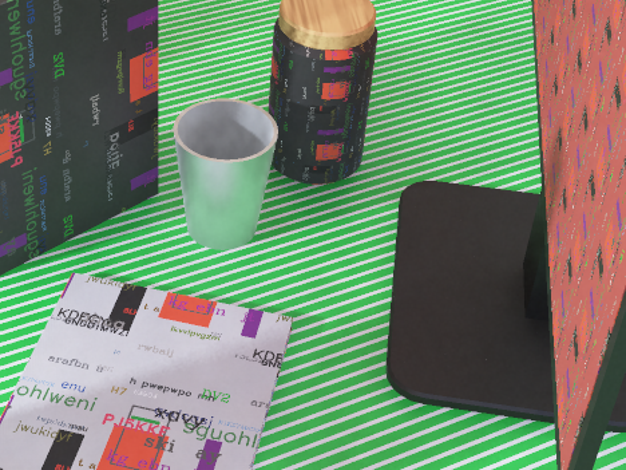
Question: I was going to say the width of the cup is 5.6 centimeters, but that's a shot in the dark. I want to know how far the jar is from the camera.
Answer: 91.7 centimeters

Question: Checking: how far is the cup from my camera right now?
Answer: 87.4 centimeters

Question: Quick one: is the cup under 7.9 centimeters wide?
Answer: yes

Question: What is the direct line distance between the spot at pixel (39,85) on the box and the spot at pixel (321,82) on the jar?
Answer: 21.3 centimeters

